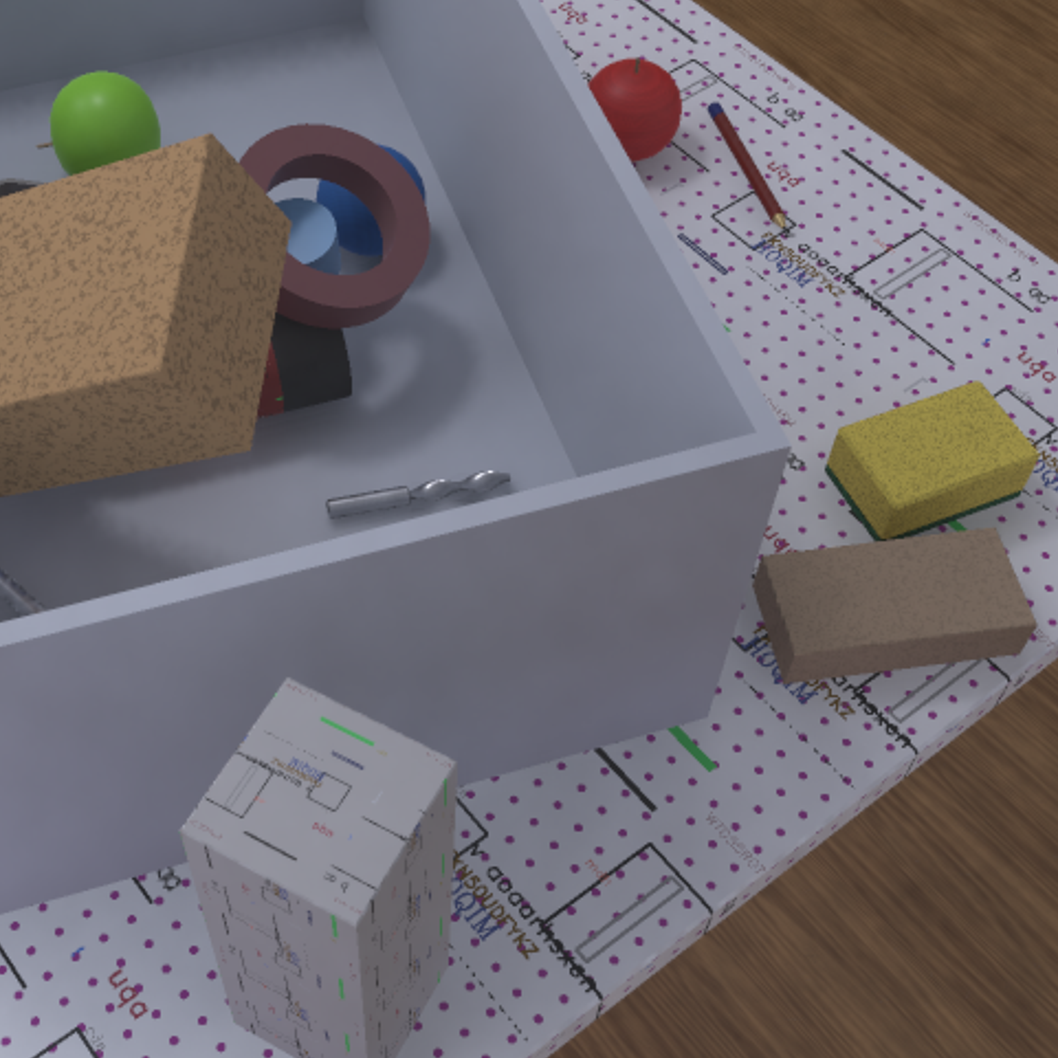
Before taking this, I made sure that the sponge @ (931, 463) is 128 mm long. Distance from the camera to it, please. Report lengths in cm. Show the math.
Physical size ~ 12.8 cm (from the question)
Endpoints: (841, 494), (1019, 429)
Size in the image = sqrt((1019 - 841)**2 + (494 - 429)**2) = 189 px
Focal length ~ 1600 px
Distance = focal length * physical size / size in the image = 1600 * 12.8 / 189 = 108.4 cm
